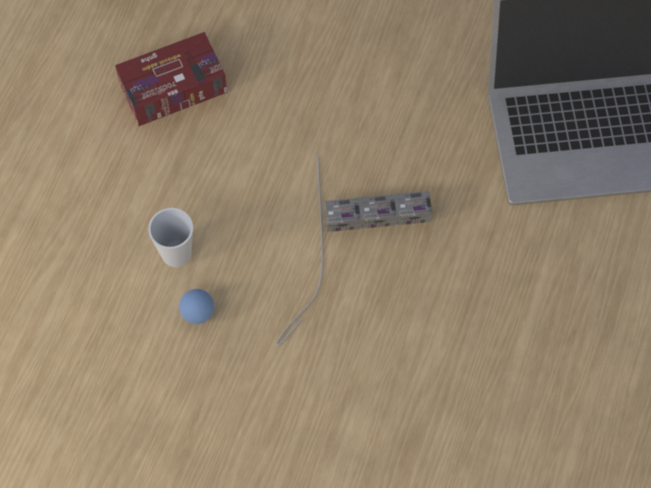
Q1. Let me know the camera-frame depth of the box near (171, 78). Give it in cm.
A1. Around 215cm.

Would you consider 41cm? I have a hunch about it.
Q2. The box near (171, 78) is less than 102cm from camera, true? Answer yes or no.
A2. No.

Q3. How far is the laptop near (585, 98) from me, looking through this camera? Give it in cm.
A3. Around 220cm.

